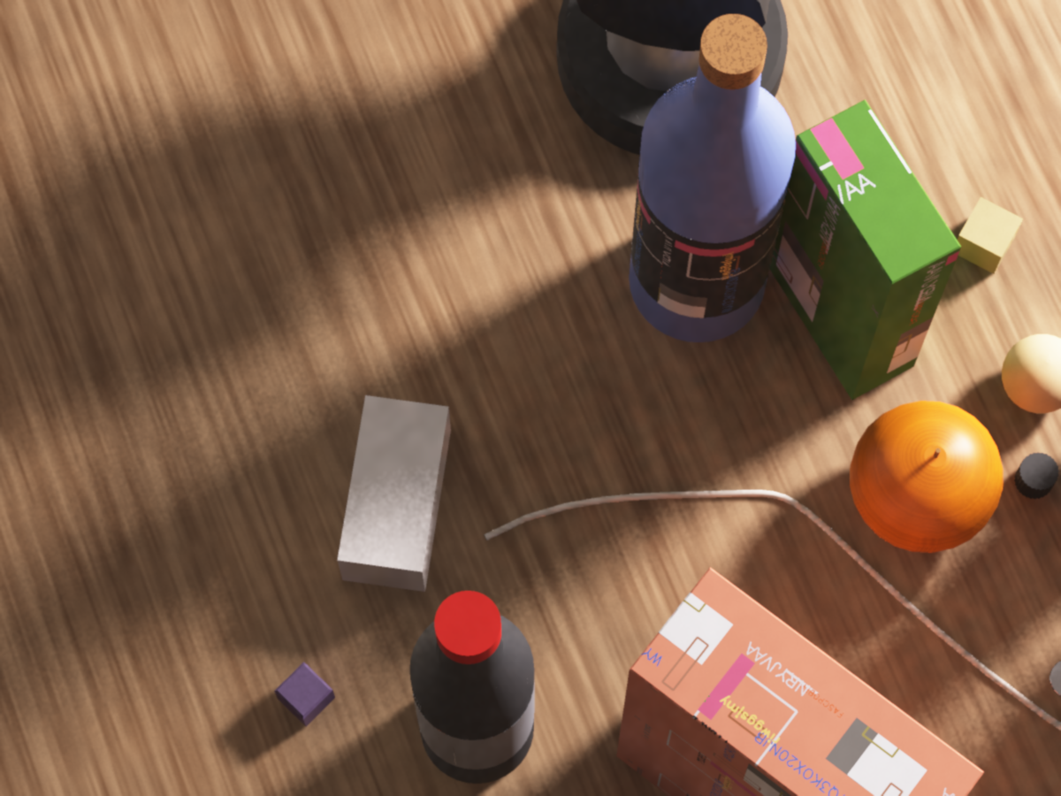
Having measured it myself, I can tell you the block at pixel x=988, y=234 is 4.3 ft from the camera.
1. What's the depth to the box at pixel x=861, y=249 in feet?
3.9 ft
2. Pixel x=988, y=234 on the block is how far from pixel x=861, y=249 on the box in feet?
0.5 ft
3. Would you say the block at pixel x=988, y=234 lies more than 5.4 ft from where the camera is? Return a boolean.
false
